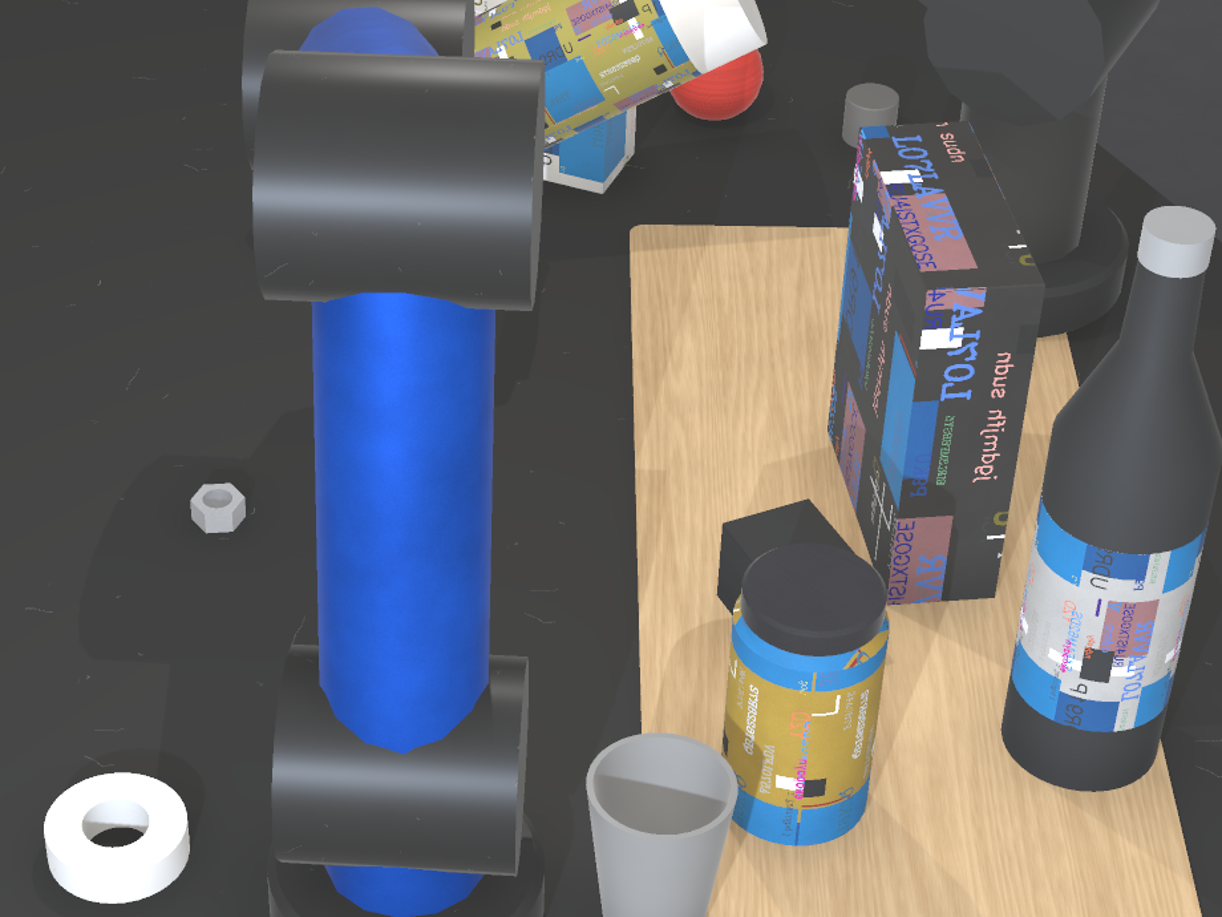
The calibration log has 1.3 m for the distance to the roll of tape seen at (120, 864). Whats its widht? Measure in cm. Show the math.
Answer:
Distance: about 130.0 cm (your figure)
Opposite edges: (45, 846), (188, 830)
Apparent size = sqrt((188 - 45)^2 + (846 - 830)^2) = 144 px
Focal length: about 2760 px
True size = distance * apparent size / focal length = 130.0 * 144 / 2760 = 6.8 cm
